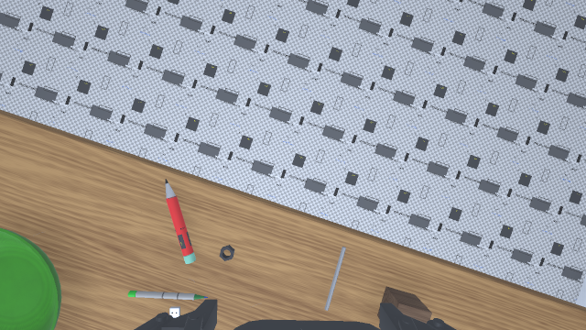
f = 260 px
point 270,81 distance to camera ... 103.1 centimetres
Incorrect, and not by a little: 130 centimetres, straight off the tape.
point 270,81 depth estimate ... 130 centimetres
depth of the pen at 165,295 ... 40.7 centimetres
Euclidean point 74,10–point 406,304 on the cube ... 182.5 centimetres
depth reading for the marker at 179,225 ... 39.9 centimetres
